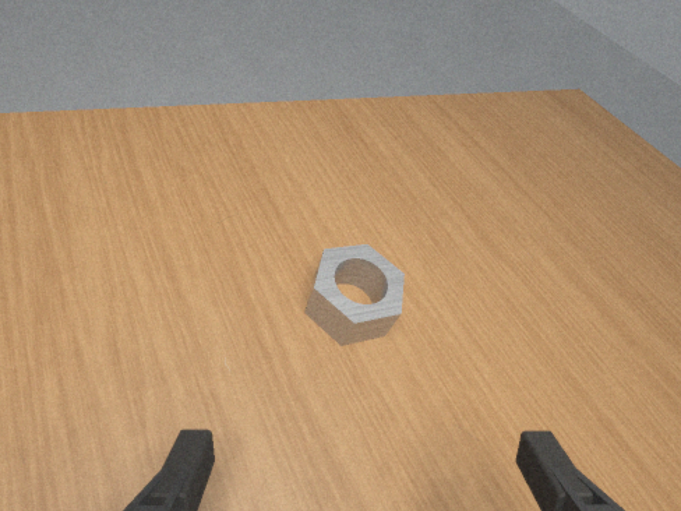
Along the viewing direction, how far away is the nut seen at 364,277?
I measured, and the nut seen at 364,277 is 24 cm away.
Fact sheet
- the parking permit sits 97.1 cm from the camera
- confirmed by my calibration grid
Using the given value, 24 cm.

